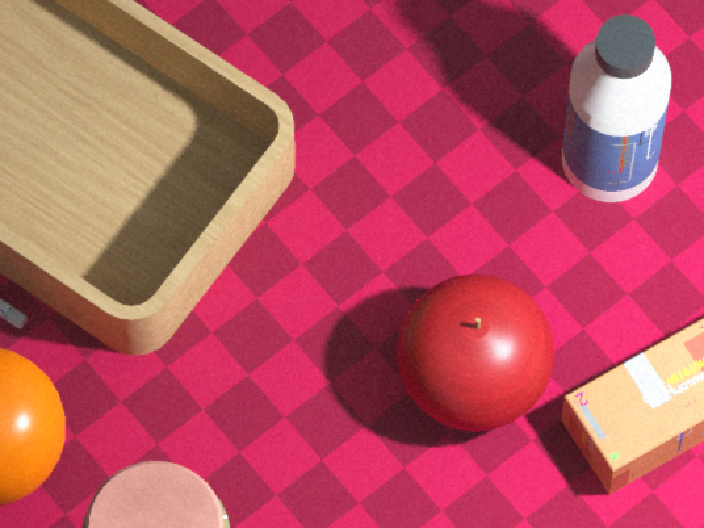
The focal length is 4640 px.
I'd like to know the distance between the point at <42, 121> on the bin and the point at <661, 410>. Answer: 1.2 ft
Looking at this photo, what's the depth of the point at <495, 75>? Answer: 8.2 ft
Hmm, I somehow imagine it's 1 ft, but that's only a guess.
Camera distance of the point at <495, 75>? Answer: 8.2 ft
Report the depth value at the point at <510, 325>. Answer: 7.8 ft
